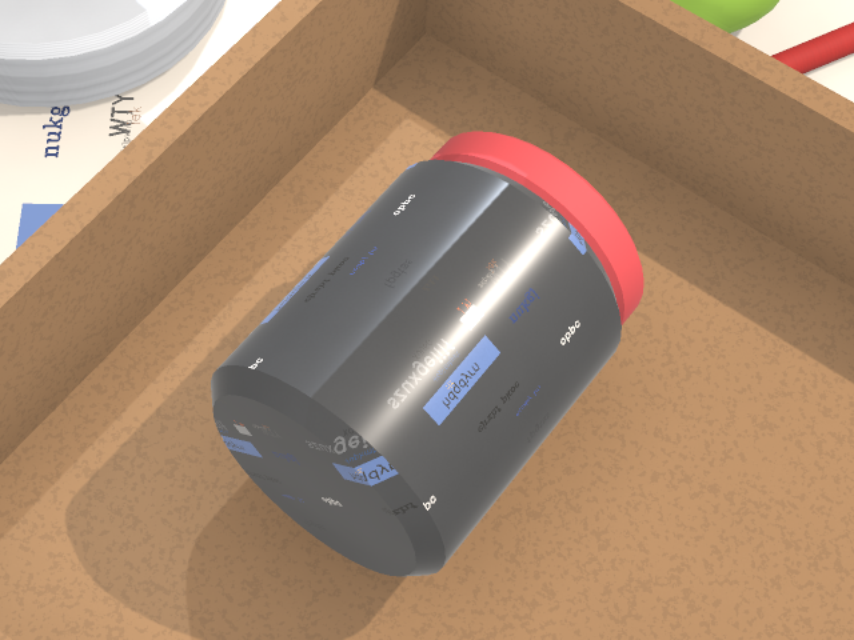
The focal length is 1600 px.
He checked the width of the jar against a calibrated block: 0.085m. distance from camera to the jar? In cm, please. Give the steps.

Real size = 8.5 cm (as stated)
Edge pixels: (330, 250), (541, 442)
Size in the image = √((541 − 330)² + (442 − 250)²) = 285 px
Depth = focal length × real size / size in the image = 1600 × 8.5 / 285 = 47.7 cm
